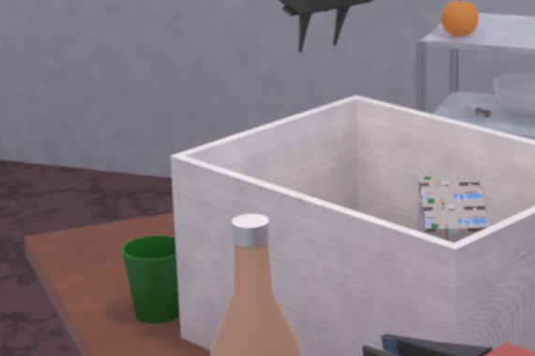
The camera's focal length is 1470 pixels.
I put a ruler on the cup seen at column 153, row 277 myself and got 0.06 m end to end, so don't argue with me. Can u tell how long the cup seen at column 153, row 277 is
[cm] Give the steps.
Real size ≈ 6.0 cm (your figure)
Answer: 6.0 cm
